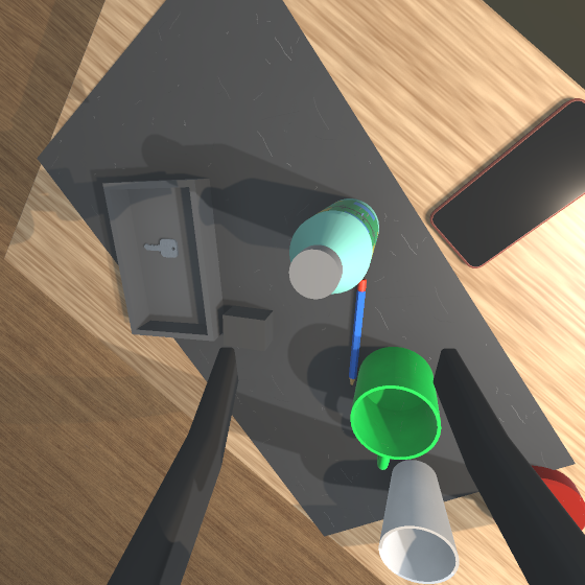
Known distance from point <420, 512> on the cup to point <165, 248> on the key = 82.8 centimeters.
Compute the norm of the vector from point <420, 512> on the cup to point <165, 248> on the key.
82.8 centimeters

